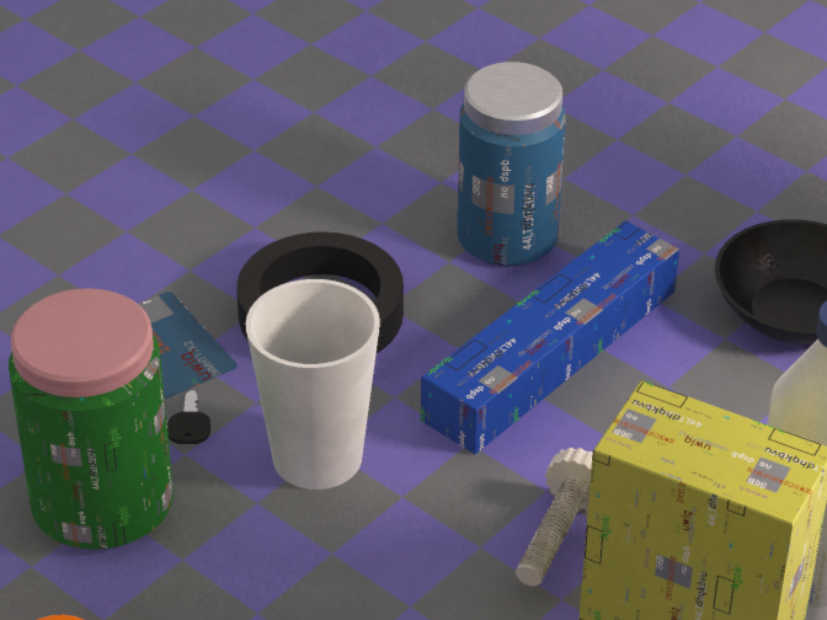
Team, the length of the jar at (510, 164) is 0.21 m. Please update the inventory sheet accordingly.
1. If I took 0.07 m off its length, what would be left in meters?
0.14 m
